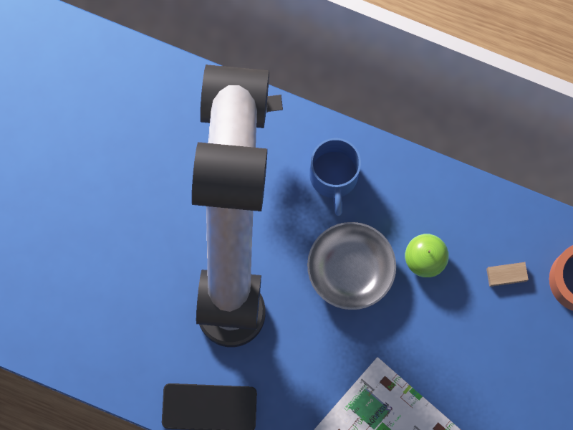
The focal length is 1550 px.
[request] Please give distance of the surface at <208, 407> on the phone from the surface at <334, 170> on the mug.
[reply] around 42 centimeters
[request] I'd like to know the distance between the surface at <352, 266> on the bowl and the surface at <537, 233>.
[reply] around 29 centimeters
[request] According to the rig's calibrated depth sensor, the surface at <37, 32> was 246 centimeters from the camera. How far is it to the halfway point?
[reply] 123 centimeters
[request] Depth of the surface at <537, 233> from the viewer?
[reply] around 240 centimeters
